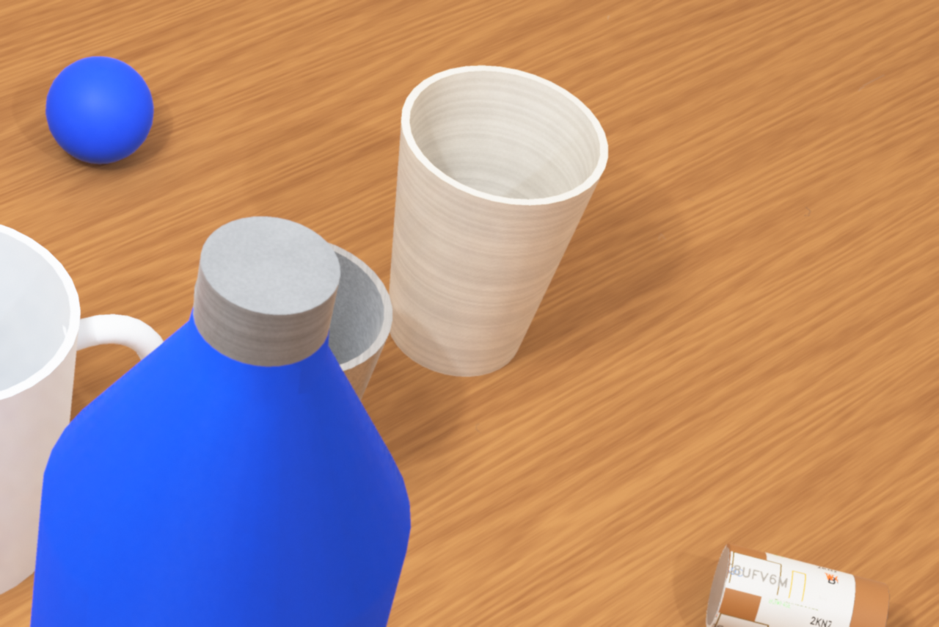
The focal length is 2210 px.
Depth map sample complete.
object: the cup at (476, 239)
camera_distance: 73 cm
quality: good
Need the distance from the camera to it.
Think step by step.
Depth = 73.0 cm, as given
No estimate is needed, so the answer is 73.0 cm.
